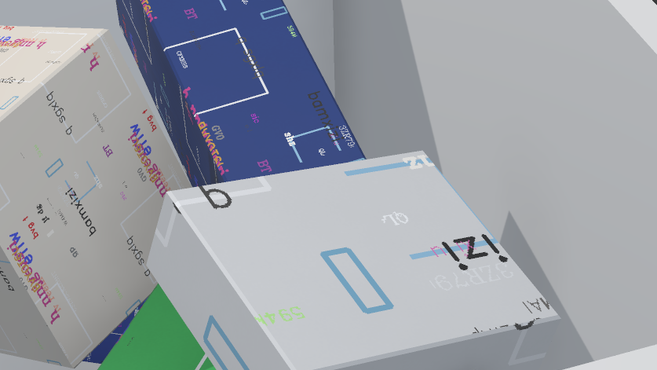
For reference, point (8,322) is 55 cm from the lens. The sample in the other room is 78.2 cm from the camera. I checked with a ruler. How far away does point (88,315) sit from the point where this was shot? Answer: 54.5 cm
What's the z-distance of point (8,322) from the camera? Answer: 55 cm
